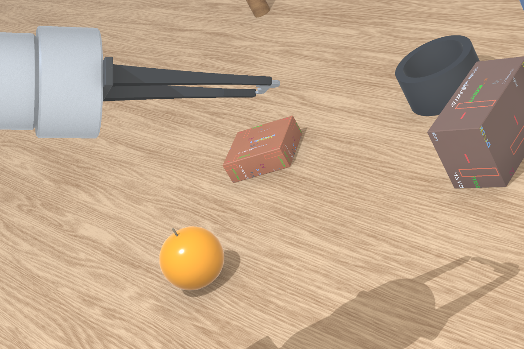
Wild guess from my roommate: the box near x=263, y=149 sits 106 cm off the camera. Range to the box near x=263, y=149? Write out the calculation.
Real span ≈ 9.8 cm
Edge pixels: (224, 161), (300, 138)
Span in the image = √((300 - 224)² + (161 - 138)²) = 79 px
Focal length ≈ 1190 px
Distance from the camera = focal length · real span / span in the image = 1190 · 9.8 / 79 = 147.6 cm
